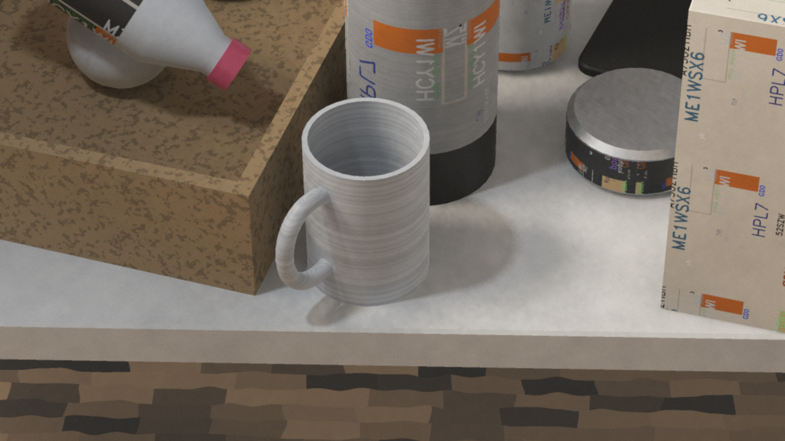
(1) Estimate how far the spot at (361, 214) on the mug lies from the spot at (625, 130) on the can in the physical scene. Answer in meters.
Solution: Approximately 0.19 m.
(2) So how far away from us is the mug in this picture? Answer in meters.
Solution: Approximately 1.27 m.
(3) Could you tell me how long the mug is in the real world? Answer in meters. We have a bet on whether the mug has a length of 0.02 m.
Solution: Approximately 0.12 m.
